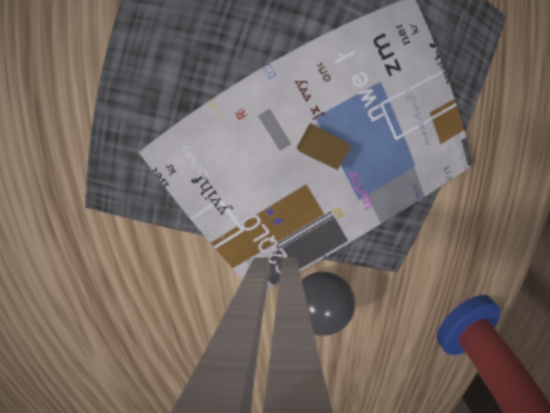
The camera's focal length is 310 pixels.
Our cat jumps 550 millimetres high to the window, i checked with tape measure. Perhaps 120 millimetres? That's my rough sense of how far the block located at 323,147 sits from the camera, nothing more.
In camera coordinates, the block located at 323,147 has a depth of 195 millimetres.
